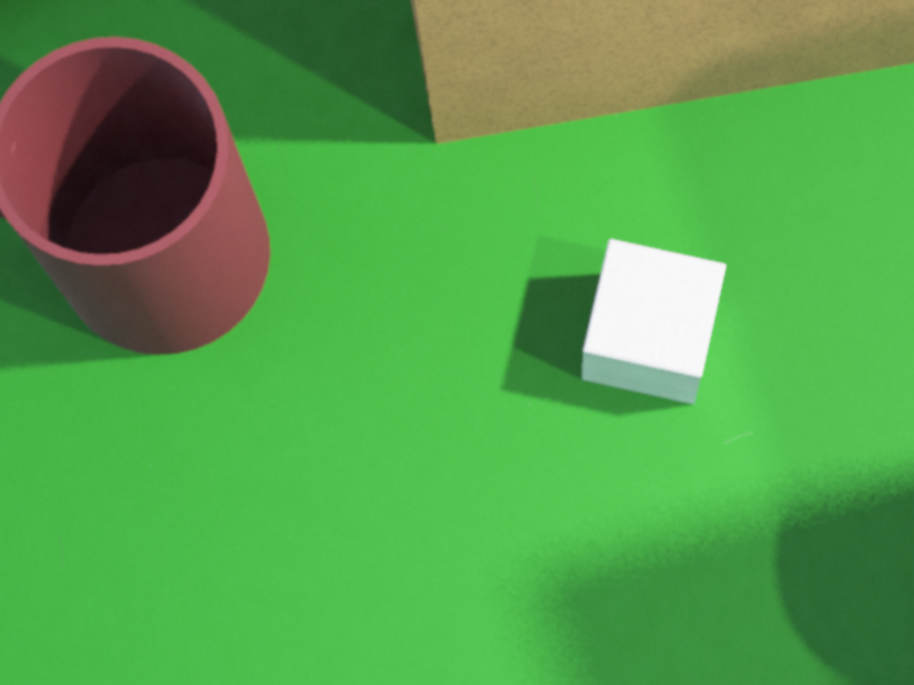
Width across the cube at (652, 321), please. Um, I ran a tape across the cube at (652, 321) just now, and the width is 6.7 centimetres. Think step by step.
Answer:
Real size ≈ 6.7 cm, as given
Answer: 6.7 cm
